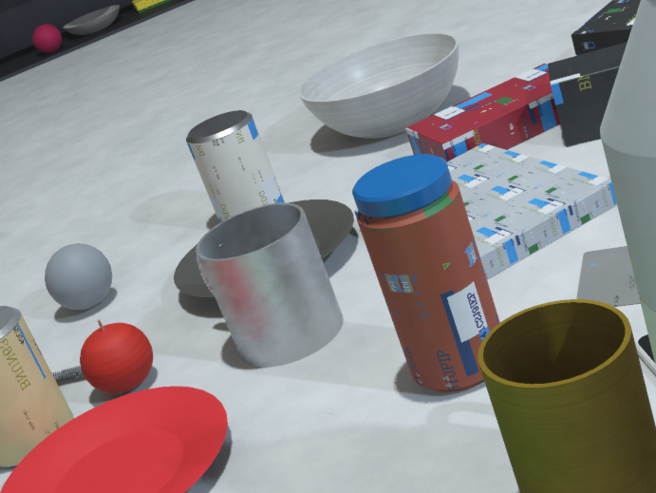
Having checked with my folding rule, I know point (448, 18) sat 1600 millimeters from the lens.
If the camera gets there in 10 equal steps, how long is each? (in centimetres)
16 centimeters

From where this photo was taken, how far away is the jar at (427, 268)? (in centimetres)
68.2 centimeters

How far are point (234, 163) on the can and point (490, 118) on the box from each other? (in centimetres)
26.3 centimeters

